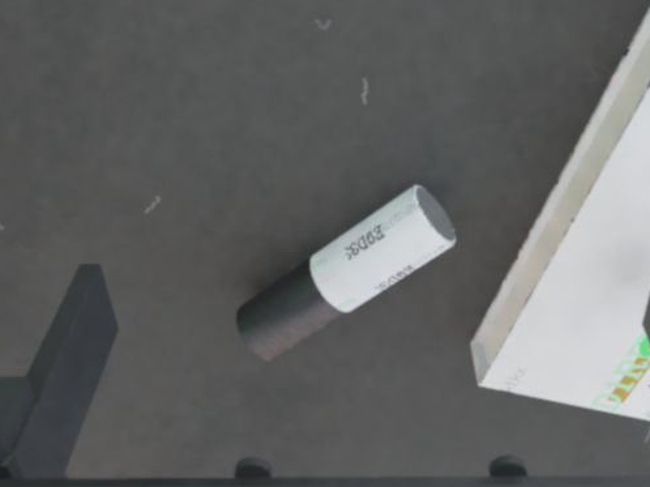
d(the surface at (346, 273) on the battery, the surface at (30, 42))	7.3 centimetres
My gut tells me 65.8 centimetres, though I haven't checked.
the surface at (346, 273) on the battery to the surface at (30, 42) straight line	7.3 centimetres
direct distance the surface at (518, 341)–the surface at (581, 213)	3.5 centimetres
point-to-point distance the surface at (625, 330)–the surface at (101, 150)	11.6 centimetres
